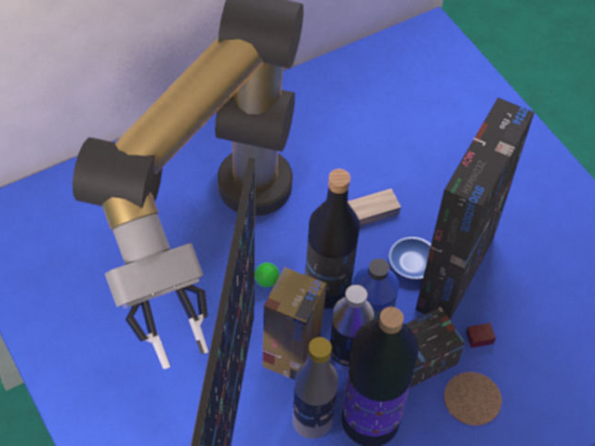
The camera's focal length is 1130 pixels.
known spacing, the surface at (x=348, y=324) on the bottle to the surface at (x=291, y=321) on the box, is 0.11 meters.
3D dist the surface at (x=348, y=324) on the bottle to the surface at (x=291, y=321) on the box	0.11 meters
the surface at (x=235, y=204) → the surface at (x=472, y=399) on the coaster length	0.59 meters
